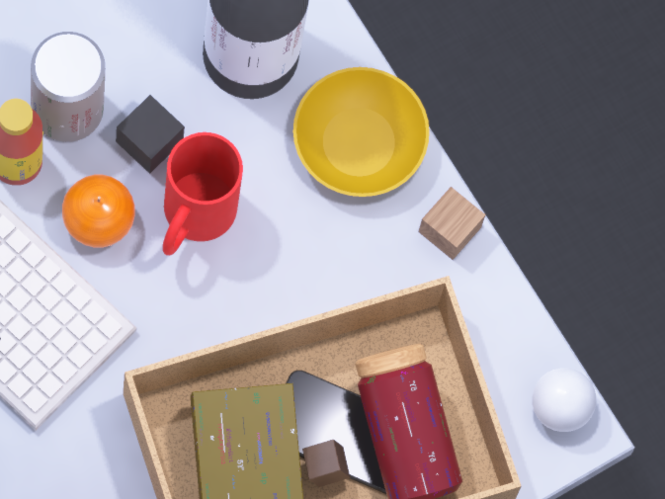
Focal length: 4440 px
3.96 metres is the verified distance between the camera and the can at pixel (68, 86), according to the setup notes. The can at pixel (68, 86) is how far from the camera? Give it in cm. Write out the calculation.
Depth ≈ 396.0 cm (your figure)
No estimate is needed, so the answer is 396.0 cm.
